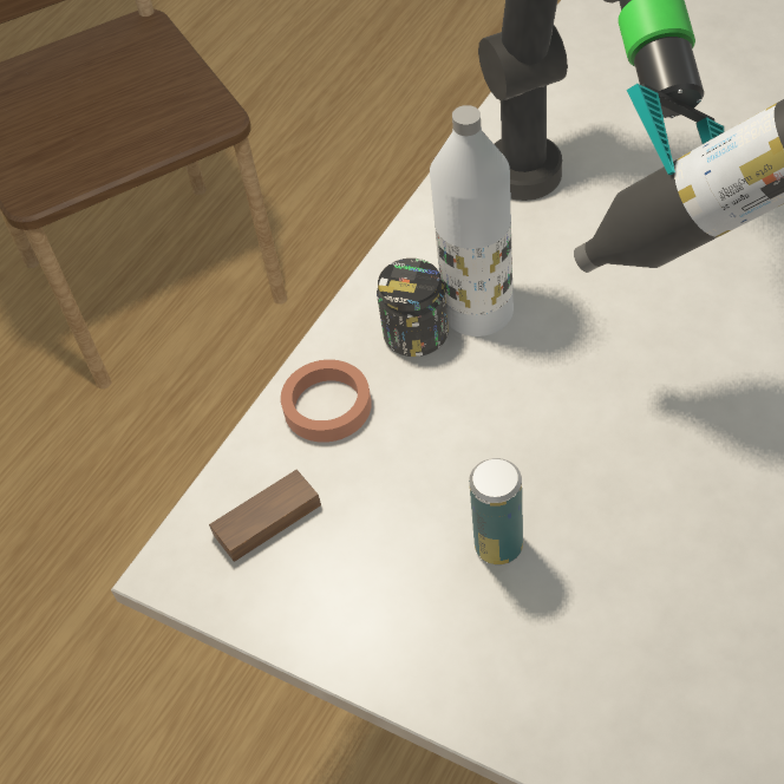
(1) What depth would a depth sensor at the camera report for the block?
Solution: 1.4 metres
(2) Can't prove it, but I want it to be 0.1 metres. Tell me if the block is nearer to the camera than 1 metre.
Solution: no
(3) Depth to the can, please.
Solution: 1.3 metres
